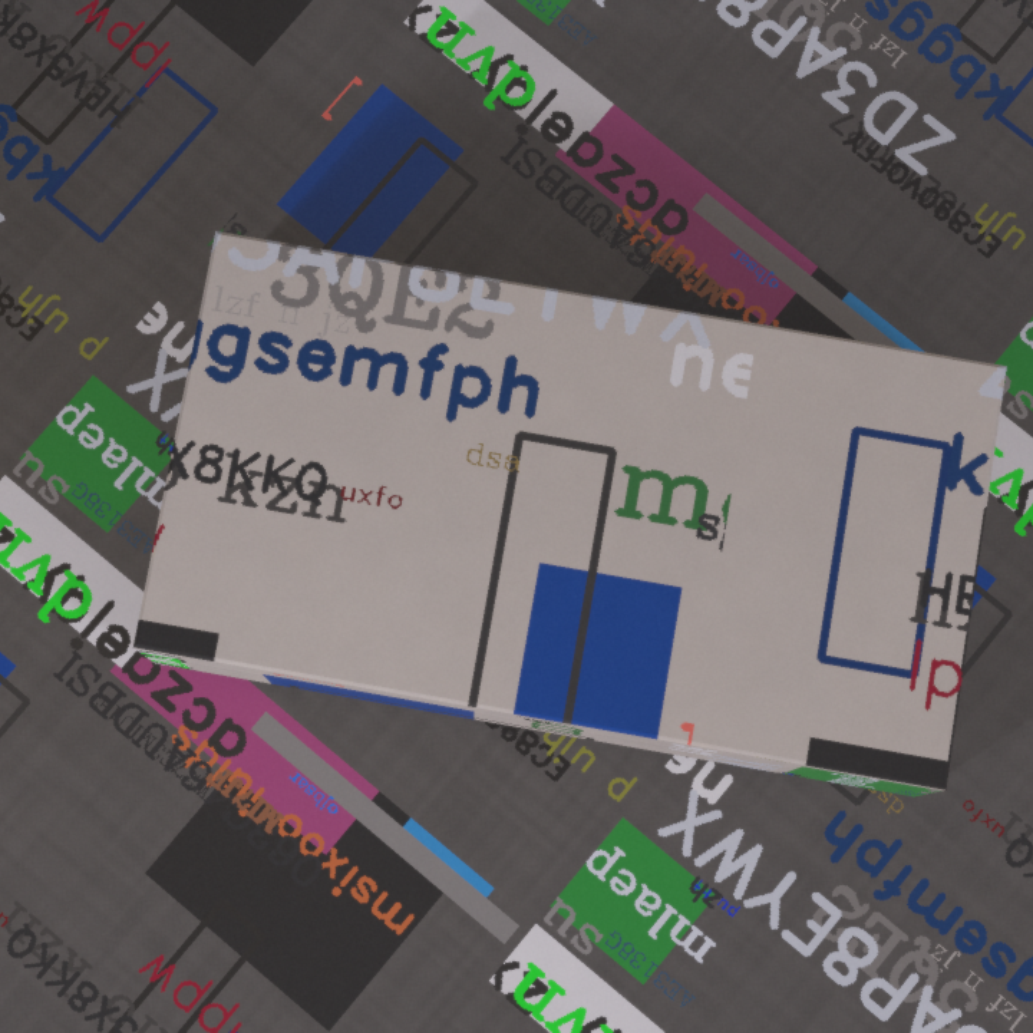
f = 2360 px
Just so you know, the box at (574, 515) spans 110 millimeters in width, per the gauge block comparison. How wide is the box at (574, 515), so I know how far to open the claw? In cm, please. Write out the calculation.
Actual size = 11.0 cm (your figure)
Answer: 11.0 cm
